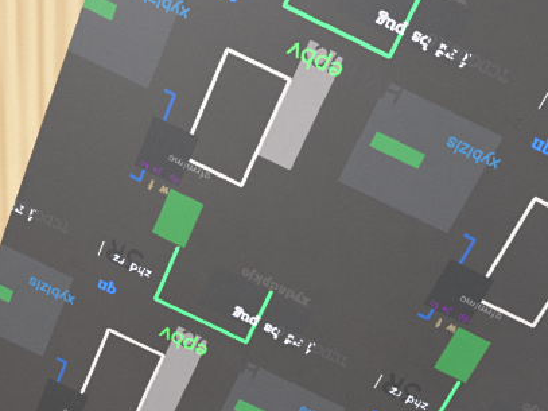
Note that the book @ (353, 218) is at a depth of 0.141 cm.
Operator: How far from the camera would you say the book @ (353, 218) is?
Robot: I think there's been a mix-up: it looks like 0.141 m, not 0.141 cm.
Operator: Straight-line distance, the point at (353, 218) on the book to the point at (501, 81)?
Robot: Around 0.045 m
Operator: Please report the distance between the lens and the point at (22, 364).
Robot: Around 0.161 m
